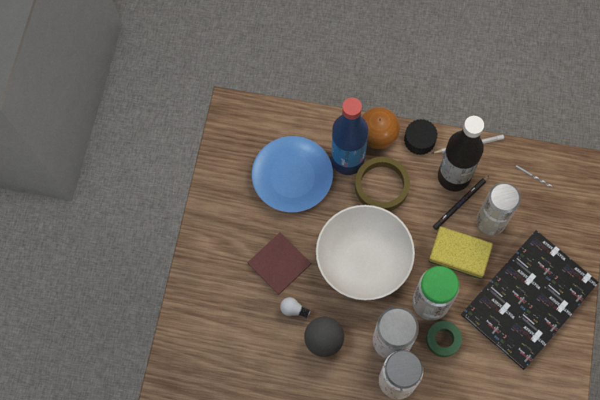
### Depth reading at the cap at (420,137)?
The cap at (420,137) sits about 5.4 feet away.

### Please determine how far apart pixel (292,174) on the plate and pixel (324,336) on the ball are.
~1 foot

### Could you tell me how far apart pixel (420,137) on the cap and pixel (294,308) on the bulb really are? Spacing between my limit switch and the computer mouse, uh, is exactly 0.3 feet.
Roughly 1.3 feet in a straight line.

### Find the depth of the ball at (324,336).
I'd estimate 5 feet.

